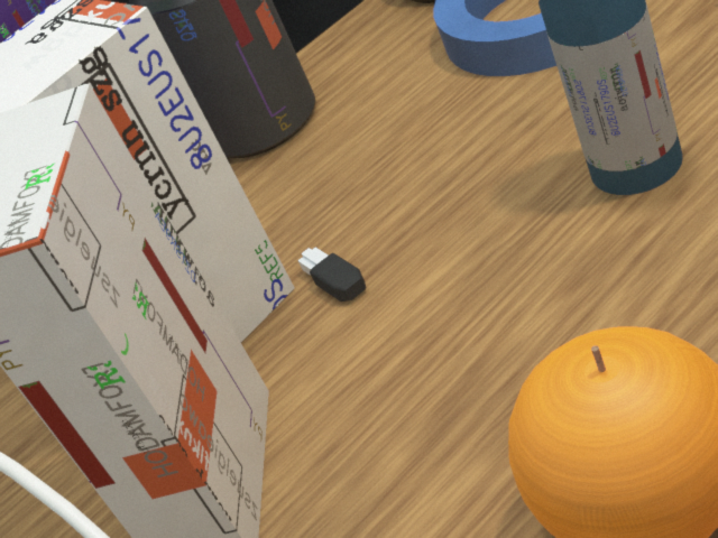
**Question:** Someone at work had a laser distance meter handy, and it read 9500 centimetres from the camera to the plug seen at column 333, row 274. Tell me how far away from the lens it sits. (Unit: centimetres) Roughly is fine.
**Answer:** It looks closer to 60 centimetres, so I'd double-check that 9500 centimetres.

